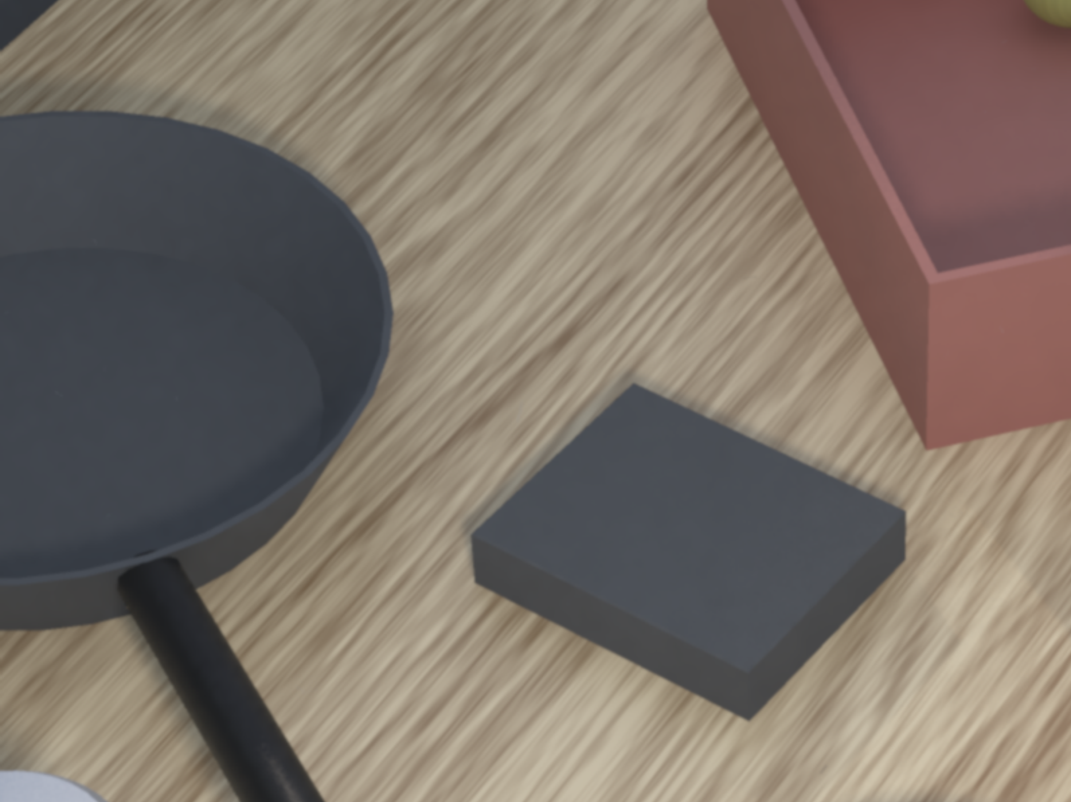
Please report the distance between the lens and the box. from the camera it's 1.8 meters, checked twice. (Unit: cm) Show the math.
Depth = 180.0 cm (as stated)
Answer: 180.0 cm
